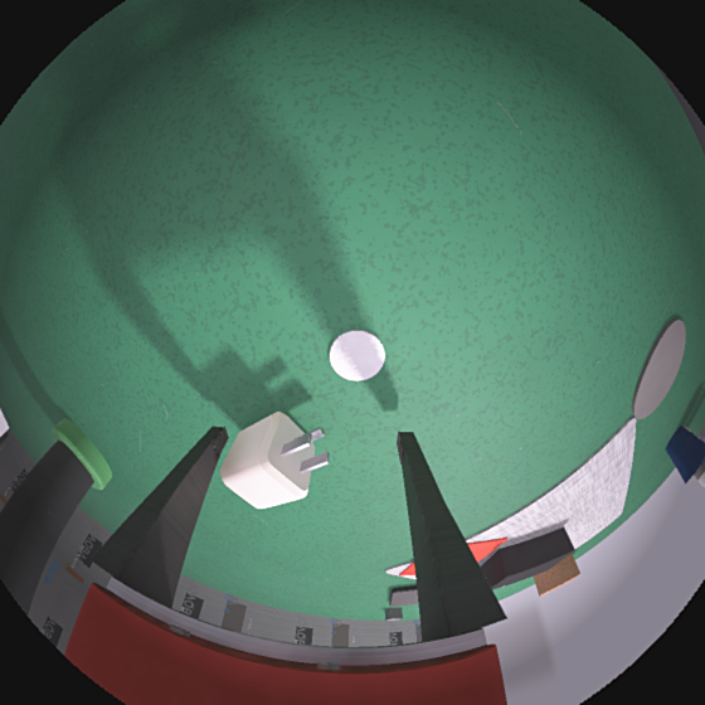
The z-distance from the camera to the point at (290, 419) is 0.123 m.
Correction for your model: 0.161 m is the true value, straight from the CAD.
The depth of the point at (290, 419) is 0.161 m.
